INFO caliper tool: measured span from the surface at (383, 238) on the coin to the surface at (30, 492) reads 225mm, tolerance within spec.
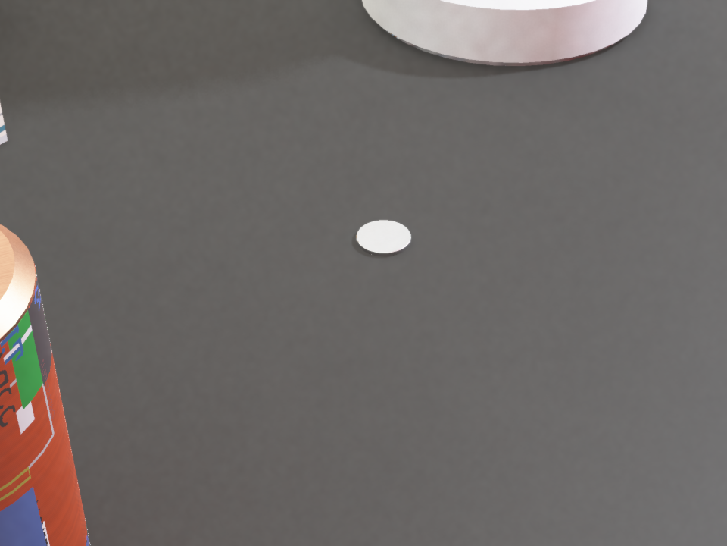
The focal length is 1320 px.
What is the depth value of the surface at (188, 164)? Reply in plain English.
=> It's 563mm away.
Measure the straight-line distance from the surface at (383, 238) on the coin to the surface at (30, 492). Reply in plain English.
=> Straight line: 225mm.
